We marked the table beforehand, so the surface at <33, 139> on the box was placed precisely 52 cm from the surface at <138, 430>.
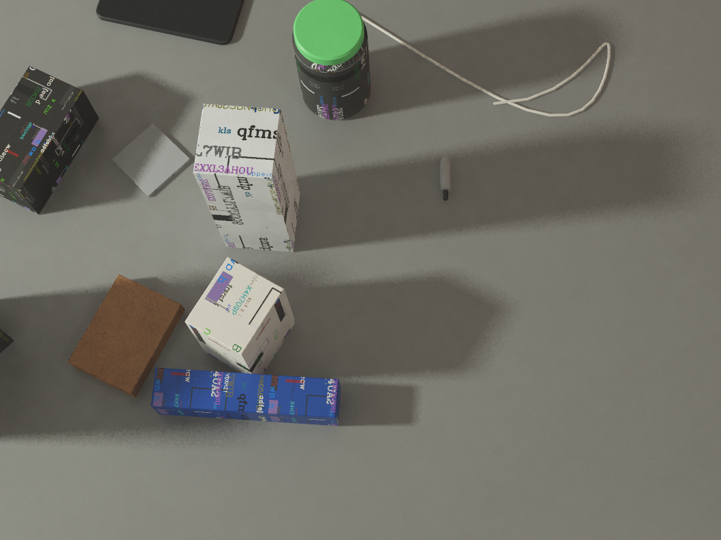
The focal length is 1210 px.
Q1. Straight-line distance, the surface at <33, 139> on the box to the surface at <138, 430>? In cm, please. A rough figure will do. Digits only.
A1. 52

